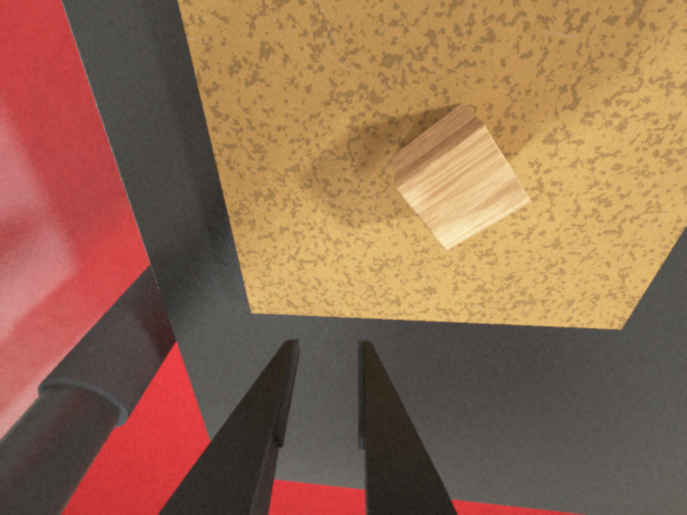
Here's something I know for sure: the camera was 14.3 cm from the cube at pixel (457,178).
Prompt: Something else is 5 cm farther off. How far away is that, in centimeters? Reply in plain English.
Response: It works out to 19.3 cm.

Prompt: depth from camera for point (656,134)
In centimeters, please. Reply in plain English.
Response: 16.5 cm.

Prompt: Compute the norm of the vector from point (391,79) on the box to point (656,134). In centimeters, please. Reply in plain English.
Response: Straight line: 13 cm.

